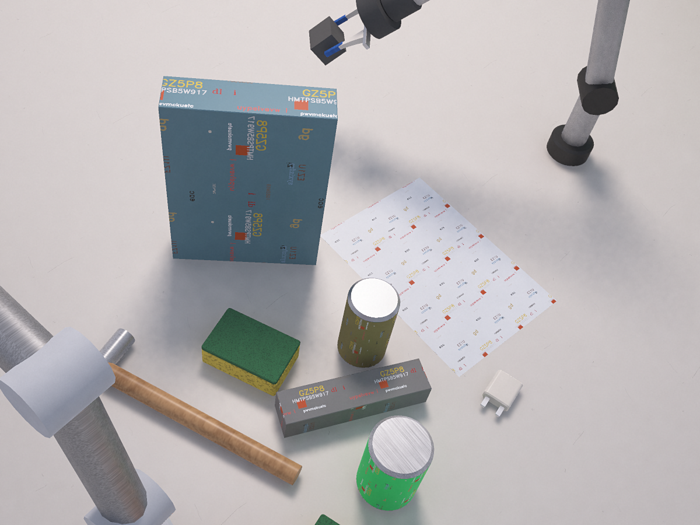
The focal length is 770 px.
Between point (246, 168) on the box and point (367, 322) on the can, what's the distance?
approx. 241 mm
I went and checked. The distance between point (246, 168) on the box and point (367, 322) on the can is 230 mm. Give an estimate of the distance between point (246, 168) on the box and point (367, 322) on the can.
230 mm
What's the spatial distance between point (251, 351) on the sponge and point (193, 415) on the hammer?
approx. 101 mm
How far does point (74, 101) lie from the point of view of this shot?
approx. 1198 mm
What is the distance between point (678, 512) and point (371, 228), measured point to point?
approx. 538 mm
